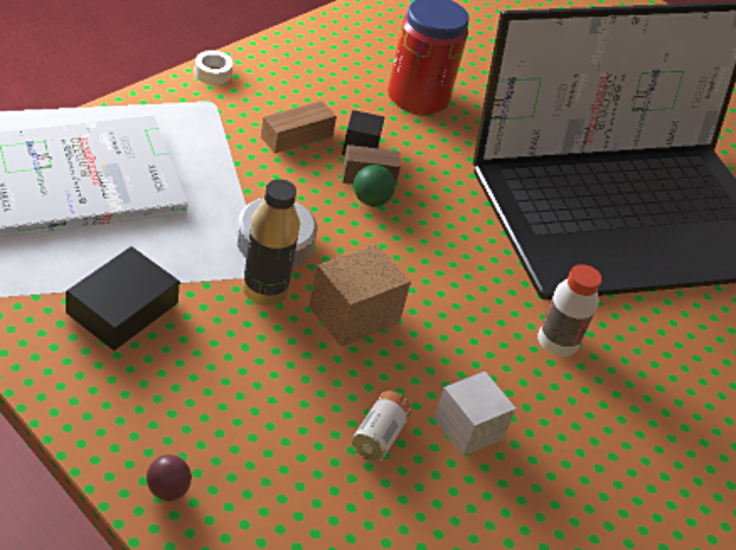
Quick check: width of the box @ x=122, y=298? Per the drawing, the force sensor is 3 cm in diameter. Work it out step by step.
Distance from the camera ≈ 117.0 cm
Endpoints: (83, 325), (160, 268)
Span in the image = √((160 - 83)² + (325 - 268)²) = 96 px
Focal length ≈ 1170 px
Actual span = distance from the camera × span in the image / focal length = 117.0 × 96 / 1170 = 9.6 cm
